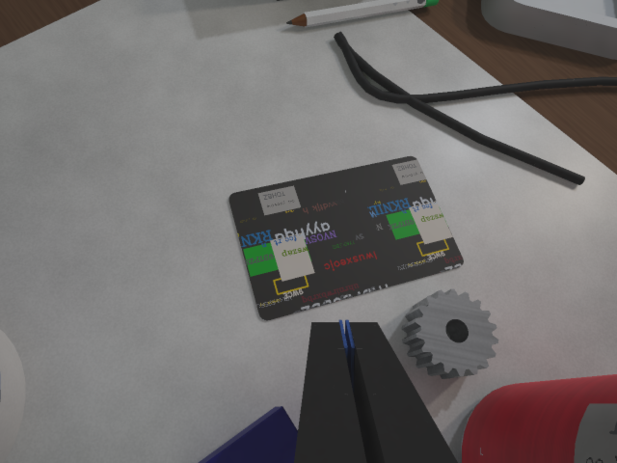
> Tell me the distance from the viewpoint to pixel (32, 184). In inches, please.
Roughly 6.3 inches
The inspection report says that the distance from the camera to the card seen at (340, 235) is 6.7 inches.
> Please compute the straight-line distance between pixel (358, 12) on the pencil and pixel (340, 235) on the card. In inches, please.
Roughly 4.9 inches
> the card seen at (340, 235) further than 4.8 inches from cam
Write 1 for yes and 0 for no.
1
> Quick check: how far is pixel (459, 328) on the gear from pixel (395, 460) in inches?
Roughly 4 inches
